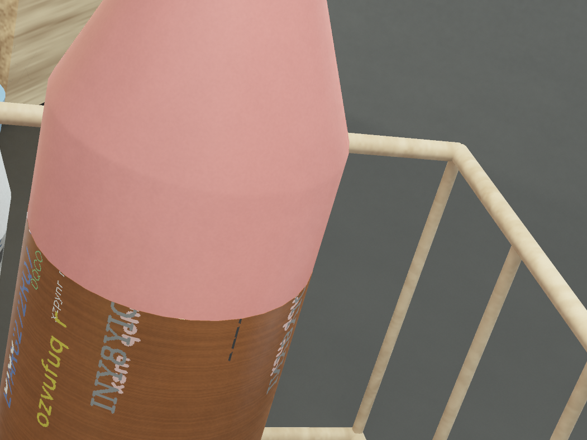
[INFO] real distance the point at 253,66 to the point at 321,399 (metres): 0.273
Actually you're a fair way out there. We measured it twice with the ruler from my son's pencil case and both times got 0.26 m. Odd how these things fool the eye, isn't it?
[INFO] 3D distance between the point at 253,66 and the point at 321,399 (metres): 0.26
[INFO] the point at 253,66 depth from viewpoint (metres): 0.252
